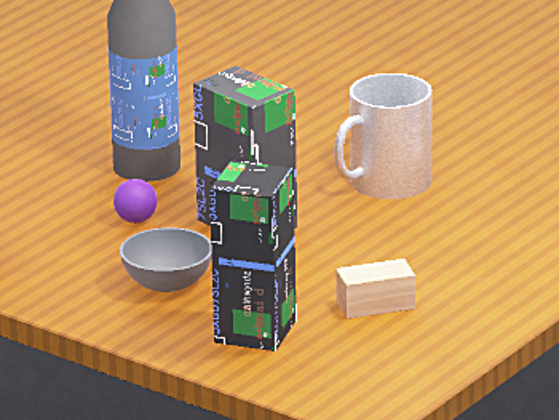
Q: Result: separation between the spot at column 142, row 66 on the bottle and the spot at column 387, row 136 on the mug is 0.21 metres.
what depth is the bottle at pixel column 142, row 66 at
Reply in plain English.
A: The bottle at pixel column 142, row 66 has a depth from the camera of 3.21 metres.
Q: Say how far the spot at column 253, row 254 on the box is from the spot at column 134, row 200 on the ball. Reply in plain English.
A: The distance from the spot at column 253, row 254 on the box to the spot at column 134, row 200 on the ball is 0.23 metres.
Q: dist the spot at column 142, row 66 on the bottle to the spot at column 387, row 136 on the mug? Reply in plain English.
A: The Euclidean distance from the spot at column 142, row 66 on the bottle to the spot at column 387, row 136 on the mug measures 0.21 metres.
